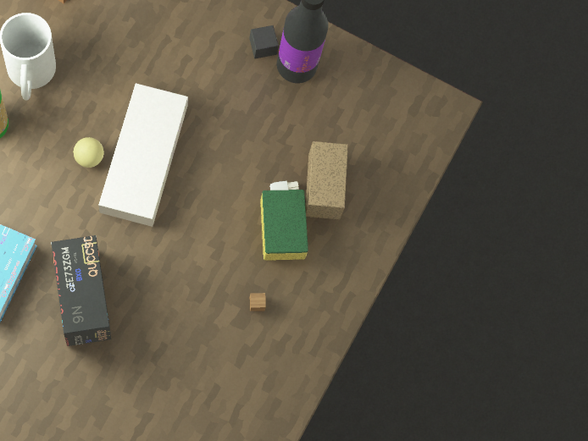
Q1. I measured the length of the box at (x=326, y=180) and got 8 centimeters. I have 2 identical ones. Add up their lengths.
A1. 16 centimeters

